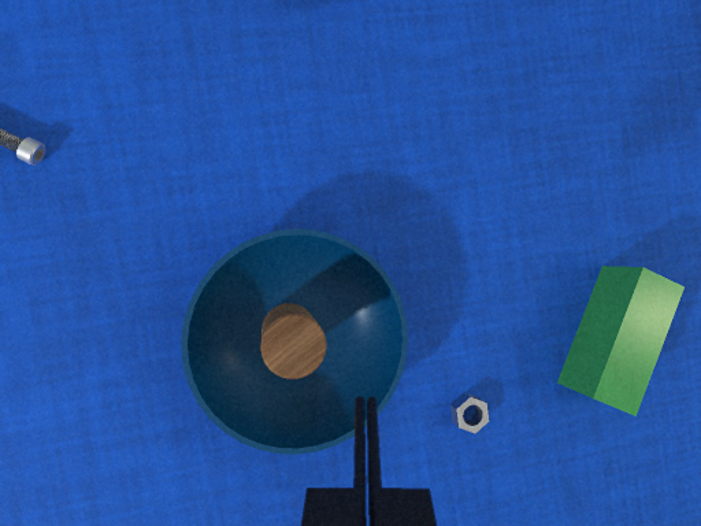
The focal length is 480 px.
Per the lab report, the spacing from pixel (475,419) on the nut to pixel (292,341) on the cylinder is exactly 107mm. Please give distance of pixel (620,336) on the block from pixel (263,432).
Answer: From pixel (620,336) on the block to pixel (263,432) it is 160mm.
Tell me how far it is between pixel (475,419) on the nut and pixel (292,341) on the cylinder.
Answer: Pixel (475,419) on the nut and pixel (292,341) on the cylinder are 107mm apart.
